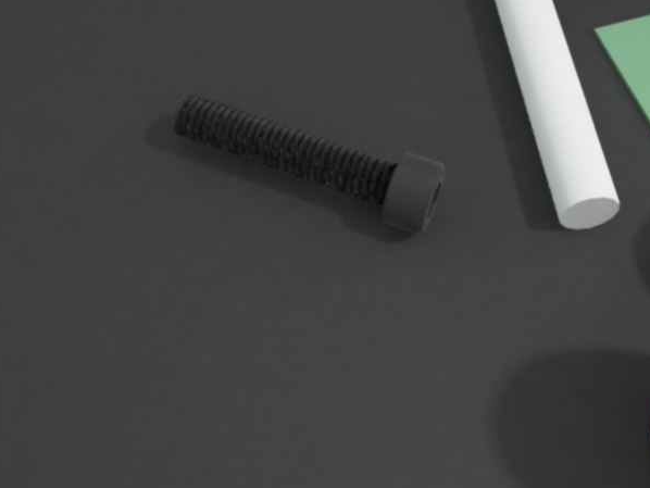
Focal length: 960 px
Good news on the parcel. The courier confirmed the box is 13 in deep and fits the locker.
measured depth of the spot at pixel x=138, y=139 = 17.1 in
